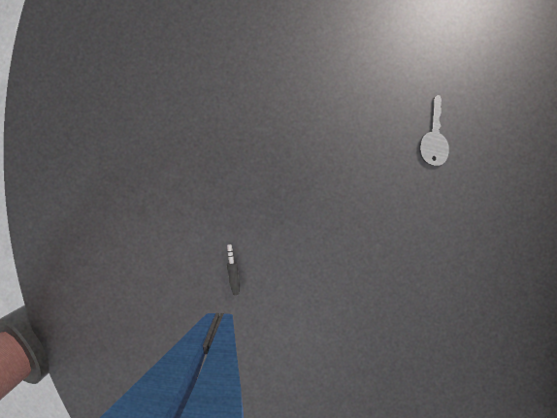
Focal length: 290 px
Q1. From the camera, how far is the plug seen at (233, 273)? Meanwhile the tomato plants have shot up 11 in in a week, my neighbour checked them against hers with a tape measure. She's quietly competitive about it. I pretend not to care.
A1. 8 in

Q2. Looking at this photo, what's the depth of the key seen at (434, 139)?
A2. 7.6 in

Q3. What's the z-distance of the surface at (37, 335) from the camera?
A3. 8.9 in

